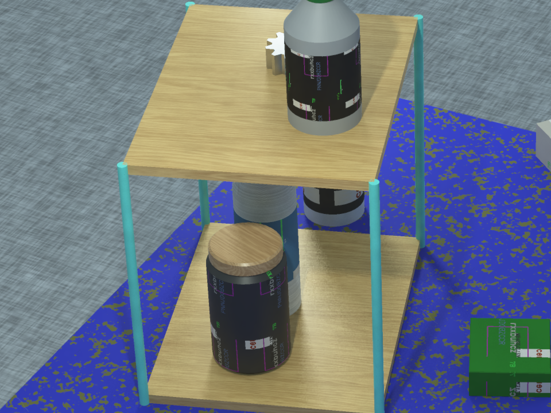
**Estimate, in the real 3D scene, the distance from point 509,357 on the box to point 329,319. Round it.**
roughly 0.2 m

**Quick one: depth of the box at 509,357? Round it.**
Somewhere near 2.2 m.

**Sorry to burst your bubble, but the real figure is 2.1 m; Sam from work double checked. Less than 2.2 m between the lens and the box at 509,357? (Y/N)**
Y

